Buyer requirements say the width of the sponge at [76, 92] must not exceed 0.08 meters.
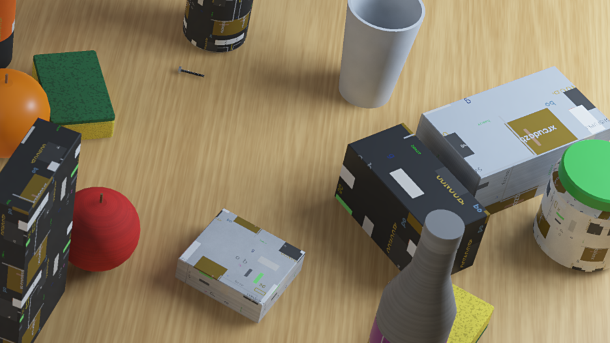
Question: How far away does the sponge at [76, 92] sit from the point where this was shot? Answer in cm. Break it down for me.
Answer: True size ≈ 5.9 cm
Opposite edges: (48, 103), (105, 86)
Apparent size = √((105 - 48)² + (103 - 86)²) = 59 px
Focal length ≈ 1710 px
Distance = focal length × true size / apparent size = 1710 × 5.9 / 59 = 171.0 cm
